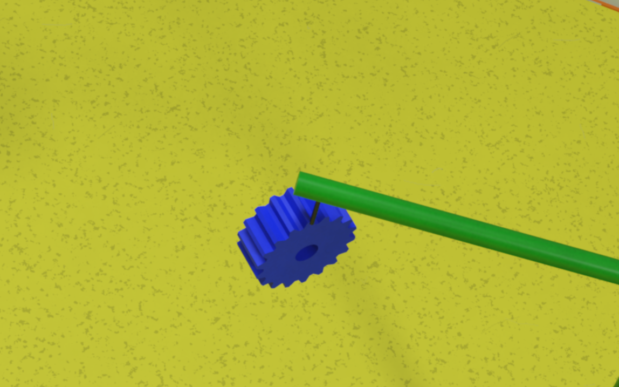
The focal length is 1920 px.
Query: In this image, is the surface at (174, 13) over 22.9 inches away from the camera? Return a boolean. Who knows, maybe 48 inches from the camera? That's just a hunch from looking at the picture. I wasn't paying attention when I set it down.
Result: True
